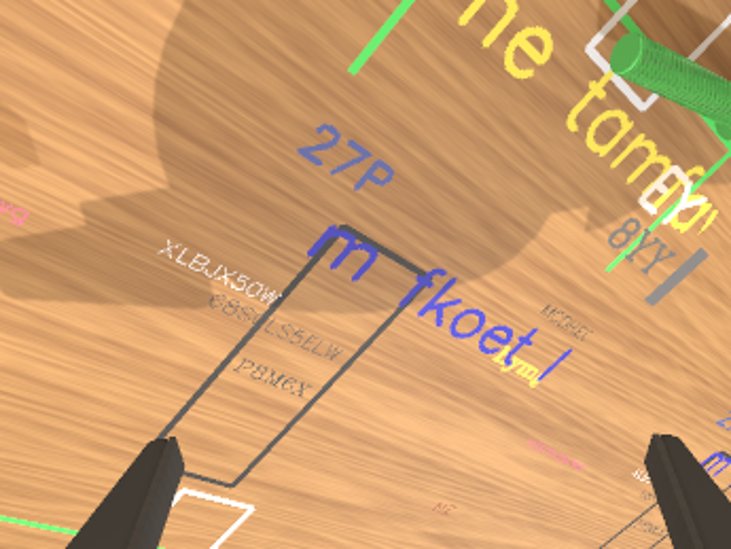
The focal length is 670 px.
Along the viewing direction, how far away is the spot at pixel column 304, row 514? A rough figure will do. Seen from the camera, the spot at pixel column 304, row 514 lies at a depth of 23 cm.
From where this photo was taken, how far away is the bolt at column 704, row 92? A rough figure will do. The distance from the camera to the bolt at column 704, row 92 is 15 cm.
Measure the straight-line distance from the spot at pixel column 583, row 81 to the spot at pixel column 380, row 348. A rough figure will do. In the real scene, the spot at pixel column 583, row 81 and the spot at pixel column 380, row 348 are separated by 9 cm, point to point.
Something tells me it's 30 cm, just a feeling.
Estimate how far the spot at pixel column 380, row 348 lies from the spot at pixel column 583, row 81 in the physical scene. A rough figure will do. In the real scene, the spot at pixel column 583, row 81 and the spot at pixel column 380, row 348 are separated by 9 cm, point to point.
